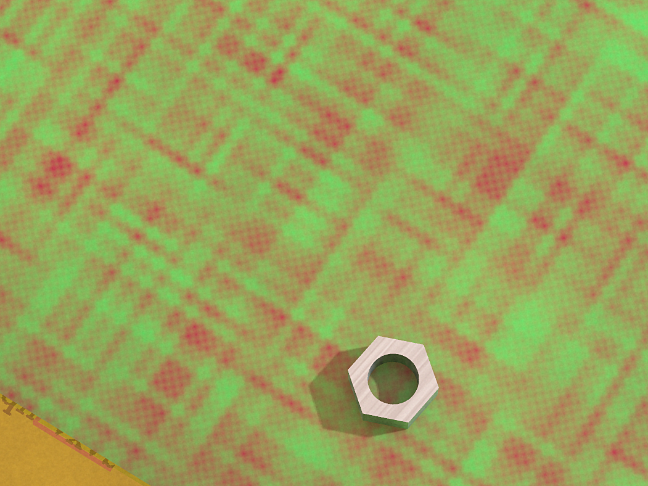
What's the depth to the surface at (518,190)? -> 440 mm
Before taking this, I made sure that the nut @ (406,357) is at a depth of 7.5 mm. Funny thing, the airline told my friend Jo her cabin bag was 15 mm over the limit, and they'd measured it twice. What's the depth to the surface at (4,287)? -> 436 mm
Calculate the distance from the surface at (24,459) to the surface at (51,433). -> 7 mm
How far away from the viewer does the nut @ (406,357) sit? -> Roughly 423 mm. The 7.5 mm figure must have the wrong number or unit.
